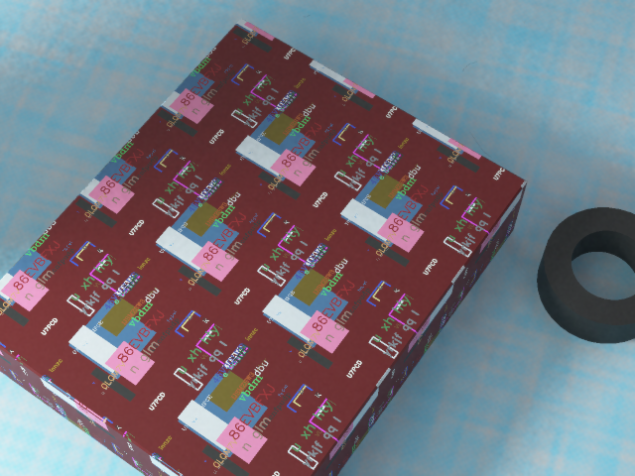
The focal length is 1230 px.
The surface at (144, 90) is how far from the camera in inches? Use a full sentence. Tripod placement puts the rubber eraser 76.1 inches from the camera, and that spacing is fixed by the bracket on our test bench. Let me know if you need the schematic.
The range from the camera to the surface at (144, 90) is 22.5 inches.
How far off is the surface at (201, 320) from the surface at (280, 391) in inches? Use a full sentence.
The segment joining the surface at (280, 391) and the surface at (201, 320) has a length of 1.6 inches.
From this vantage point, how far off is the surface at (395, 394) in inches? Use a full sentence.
Relative to the camera, the surface at (395, 394) sits at a depth of 19.6 inches.
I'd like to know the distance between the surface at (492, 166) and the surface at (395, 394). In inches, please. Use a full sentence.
In the real scene, the surface at (492, 166) and the surface at (395, 394) are separated by 4 inches, point to point.
